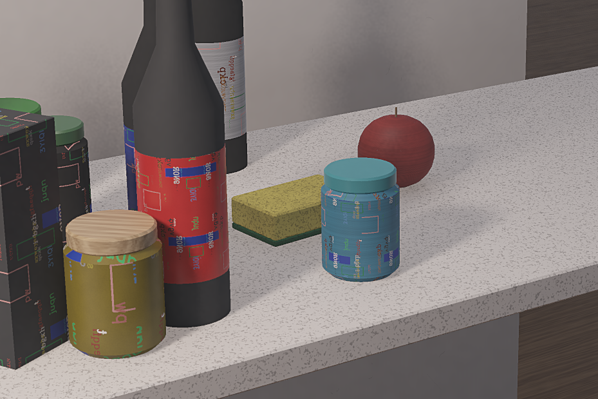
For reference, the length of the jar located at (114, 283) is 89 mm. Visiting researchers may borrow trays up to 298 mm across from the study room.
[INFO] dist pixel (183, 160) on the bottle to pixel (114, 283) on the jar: 85 mm
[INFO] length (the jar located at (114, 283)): 89 mm
